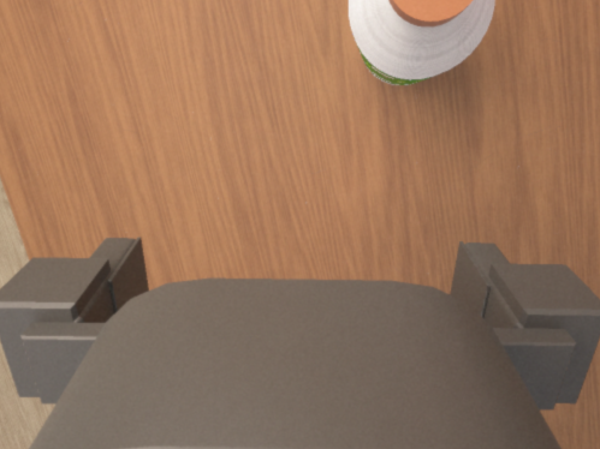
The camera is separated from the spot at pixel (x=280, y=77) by 13.2 inches.
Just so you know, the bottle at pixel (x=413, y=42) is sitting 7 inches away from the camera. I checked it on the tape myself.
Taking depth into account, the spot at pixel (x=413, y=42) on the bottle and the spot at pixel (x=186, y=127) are 8.6 inches apart.
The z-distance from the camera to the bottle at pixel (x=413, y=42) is 7 inches.
